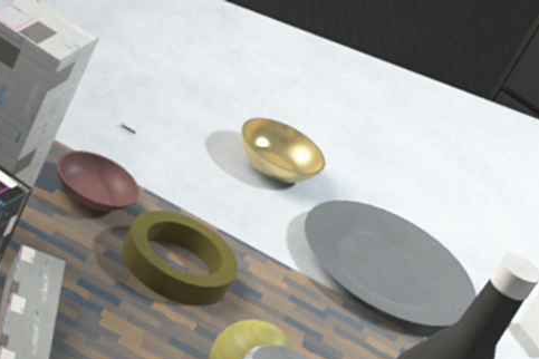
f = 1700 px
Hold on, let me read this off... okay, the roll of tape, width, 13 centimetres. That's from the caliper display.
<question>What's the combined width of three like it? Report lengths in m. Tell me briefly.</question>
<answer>That would be 0.39 m.</answer>
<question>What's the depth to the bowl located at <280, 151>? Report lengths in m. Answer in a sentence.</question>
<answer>The camera is separated from the bowl located at <280, 151> by 2.26 m.</answer>
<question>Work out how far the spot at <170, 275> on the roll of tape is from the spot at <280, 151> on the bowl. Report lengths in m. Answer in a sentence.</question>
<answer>Measured in 3D, the distance from the spot at <170, 275> on the roll of tape to the spot at <280, 151> on the bowl is 0.44 m.</answer>
